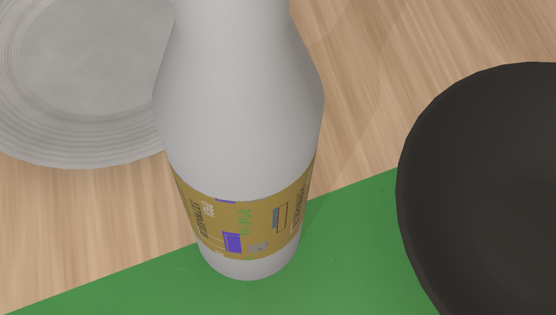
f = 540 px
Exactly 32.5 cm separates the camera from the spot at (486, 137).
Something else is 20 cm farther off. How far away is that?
52.5 cm.

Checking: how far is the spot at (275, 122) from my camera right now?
~16.3 cm.

